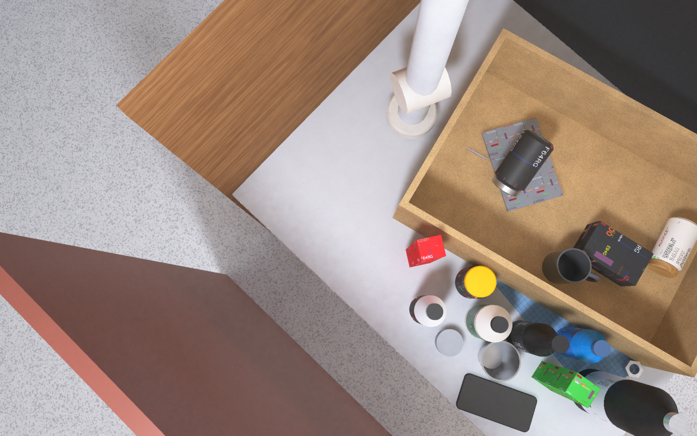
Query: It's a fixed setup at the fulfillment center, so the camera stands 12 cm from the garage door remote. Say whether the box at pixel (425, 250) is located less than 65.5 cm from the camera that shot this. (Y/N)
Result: N
